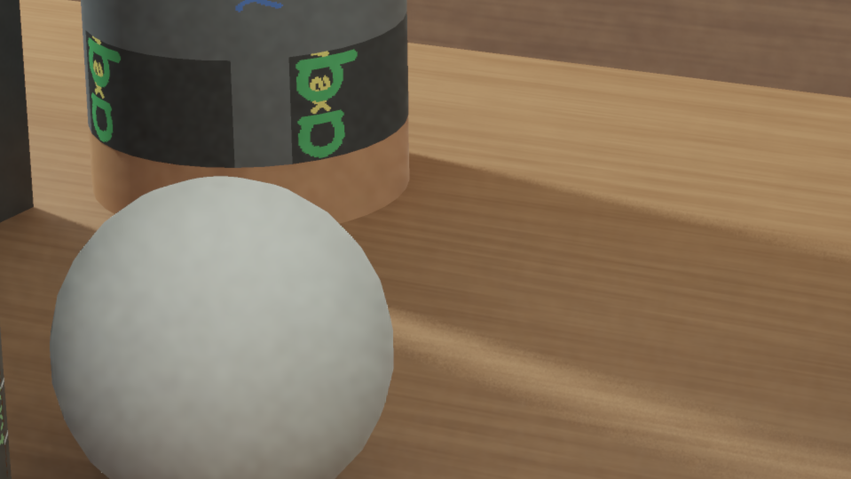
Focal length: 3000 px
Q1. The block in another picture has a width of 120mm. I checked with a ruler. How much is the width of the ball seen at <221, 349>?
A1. About 55mm.

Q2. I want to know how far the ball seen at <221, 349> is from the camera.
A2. About 466mm.

